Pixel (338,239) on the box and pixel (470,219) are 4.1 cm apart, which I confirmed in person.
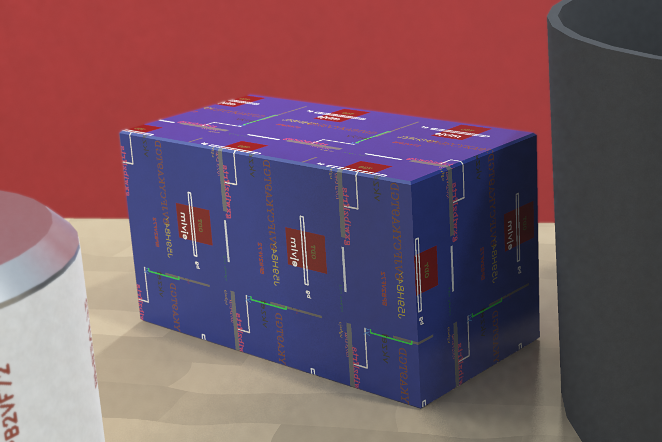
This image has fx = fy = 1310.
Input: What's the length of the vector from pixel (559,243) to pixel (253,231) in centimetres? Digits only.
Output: 10.5
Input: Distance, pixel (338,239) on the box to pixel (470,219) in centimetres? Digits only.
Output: 4.1
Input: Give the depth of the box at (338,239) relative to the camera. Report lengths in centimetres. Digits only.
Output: 40
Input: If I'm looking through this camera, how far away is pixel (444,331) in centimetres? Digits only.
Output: 39.8
